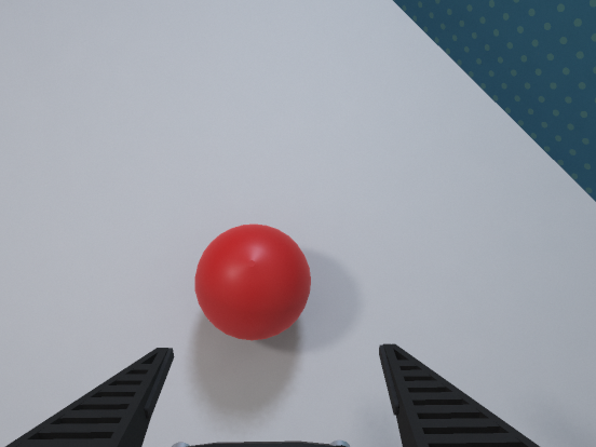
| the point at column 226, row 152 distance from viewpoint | 32.8cm |
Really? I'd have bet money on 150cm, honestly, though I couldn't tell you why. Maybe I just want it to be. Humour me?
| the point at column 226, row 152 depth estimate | 32.8cm |
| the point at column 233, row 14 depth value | 38.2cm |
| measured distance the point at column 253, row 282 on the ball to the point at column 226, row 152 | 13.6cm |
